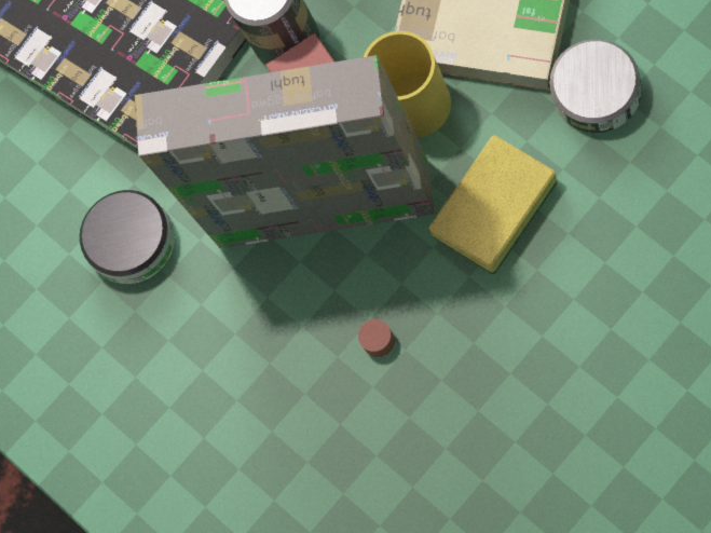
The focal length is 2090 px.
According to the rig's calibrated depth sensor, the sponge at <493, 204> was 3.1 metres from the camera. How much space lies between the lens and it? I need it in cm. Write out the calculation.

Depth ~ 310.0 cm (from the question)
Answer: 310.0 cm
